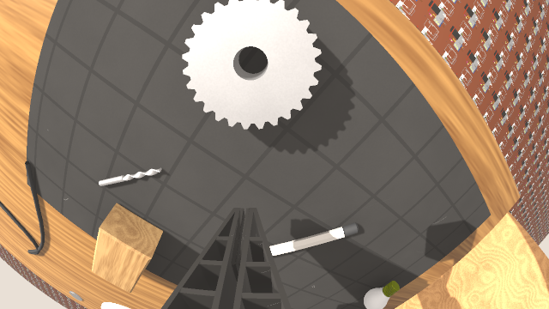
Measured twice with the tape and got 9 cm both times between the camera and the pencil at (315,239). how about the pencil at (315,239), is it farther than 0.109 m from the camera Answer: No
